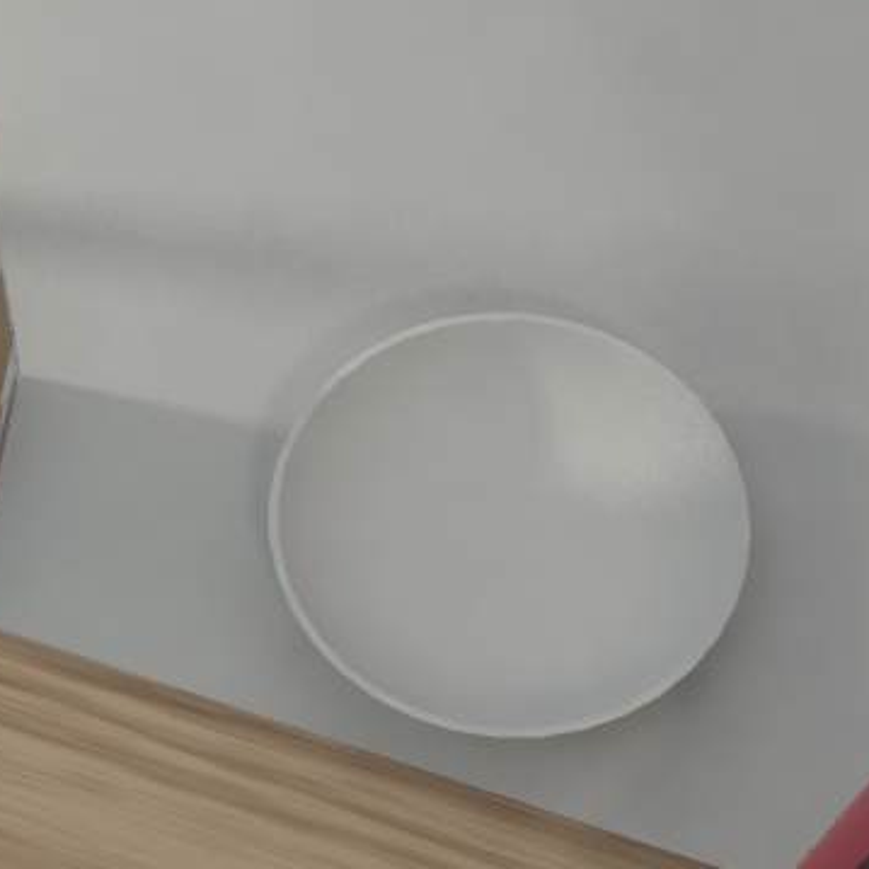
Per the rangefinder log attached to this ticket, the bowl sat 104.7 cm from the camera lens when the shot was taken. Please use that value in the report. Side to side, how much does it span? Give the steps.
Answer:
Depth = 104.7 cm, as given
Endpoints: (269, 525), (749, 525)
Size in pixels = 749 - 269 = 480 px
Focal length ~ 3190 px
Actual size = depth * size in pixels / focal length = 104.7 * 480 / 3190 = 15.8 cm
